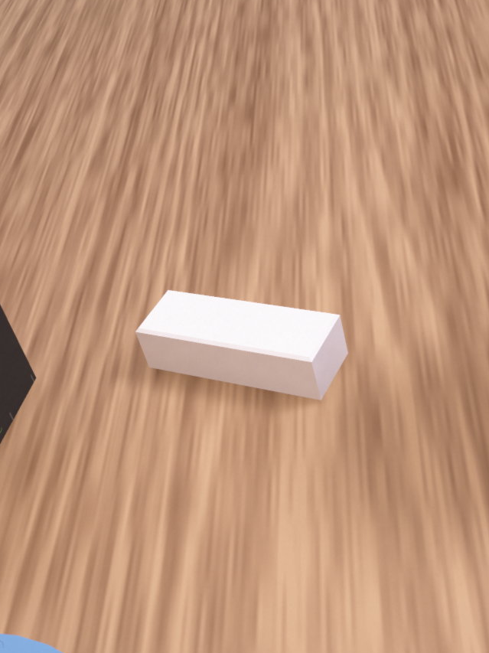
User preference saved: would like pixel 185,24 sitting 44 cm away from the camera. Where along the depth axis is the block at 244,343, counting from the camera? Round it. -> 34 cm
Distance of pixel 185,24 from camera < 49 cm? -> No
